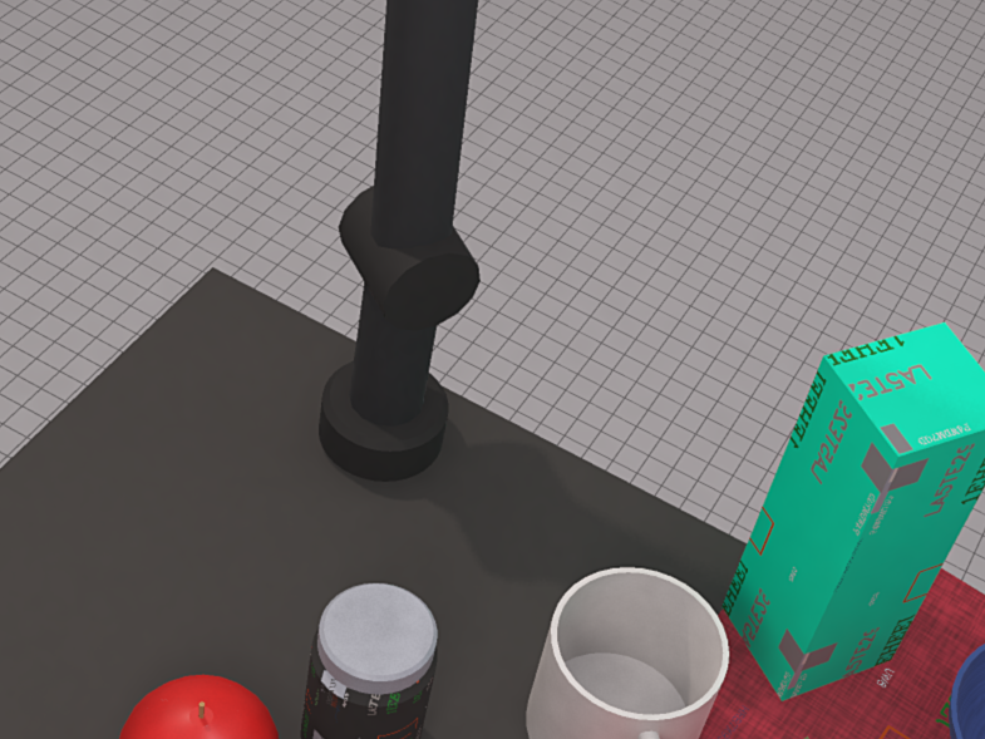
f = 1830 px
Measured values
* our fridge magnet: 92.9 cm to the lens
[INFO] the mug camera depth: 98.7 cm.
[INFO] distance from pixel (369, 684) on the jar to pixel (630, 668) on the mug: 18.6 cm.
